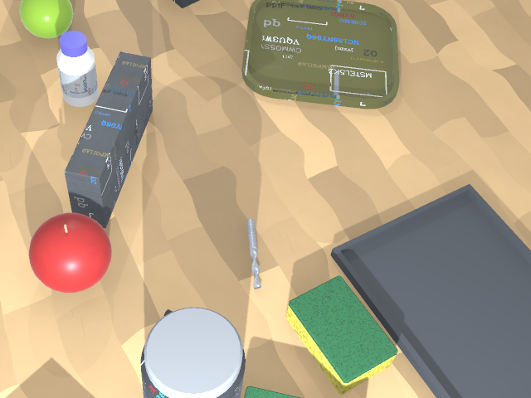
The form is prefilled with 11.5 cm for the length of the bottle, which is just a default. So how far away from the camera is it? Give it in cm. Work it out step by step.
Real size ≈ 9.3 cm
Edges: (72, 30), (81, 106)
Size in pixels = √((81 - 72)² + (106 - 30)²) = 77 px
Focal length ≈ 760 px
Distance = focal length × real size / size in pixels = 760 × 9.3 / 77 = 91.8 cm
